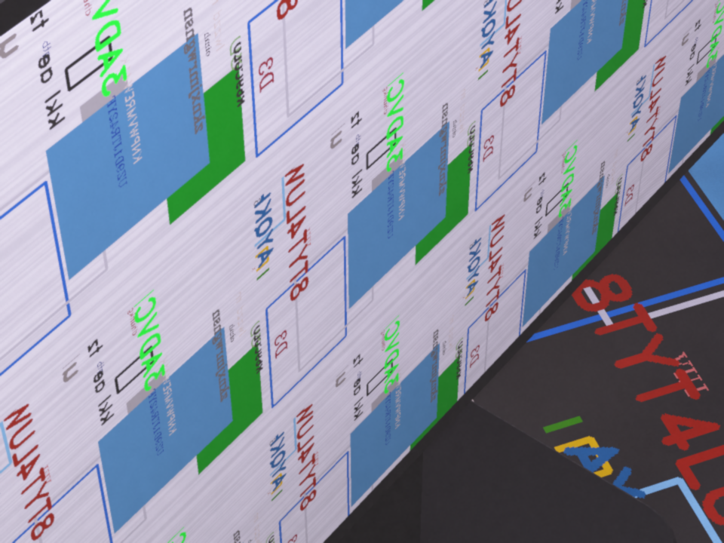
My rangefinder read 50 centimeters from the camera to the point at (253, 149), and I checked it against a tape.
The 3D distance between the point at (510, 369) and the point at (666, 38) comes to 21.5 centimeters.
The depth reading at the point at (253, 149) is 50 centimeters.
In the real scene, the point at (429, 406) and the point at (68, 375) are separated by 24.1 centimeters, point to point.
